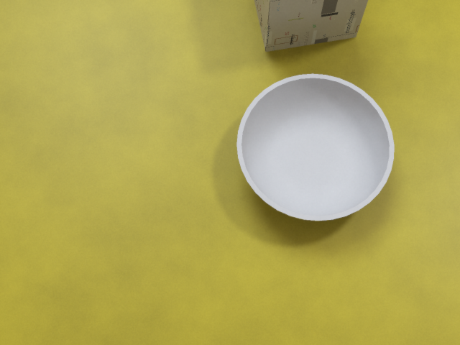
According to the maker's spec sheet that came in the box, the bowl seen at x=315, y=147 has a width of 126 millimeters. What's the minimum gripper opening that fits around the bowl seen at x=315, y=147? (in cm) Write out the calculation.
Physical size ≈ 12.6 cm (your figure)
Answer: 12.6 cm
